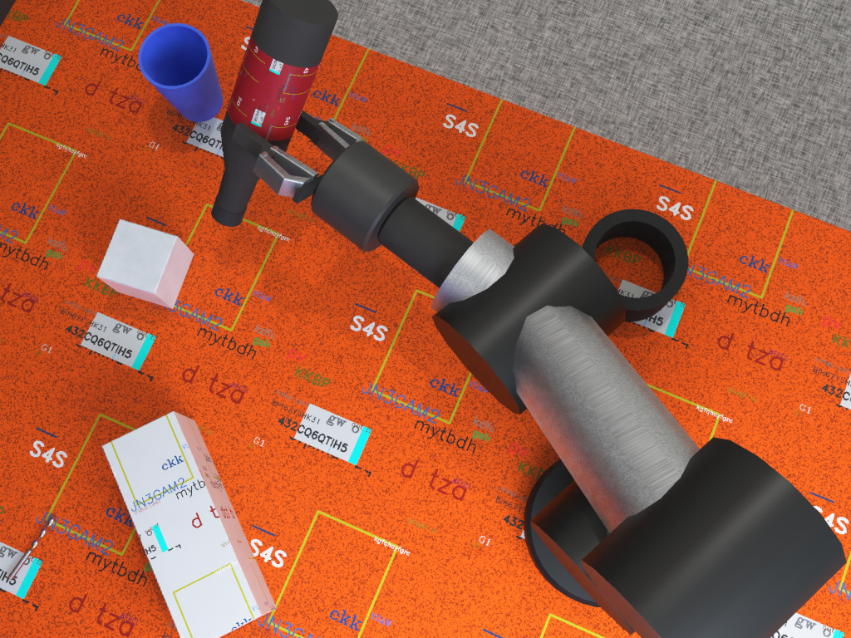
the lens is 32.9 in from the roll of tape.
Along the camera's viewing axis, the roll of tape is 32.9 in out.
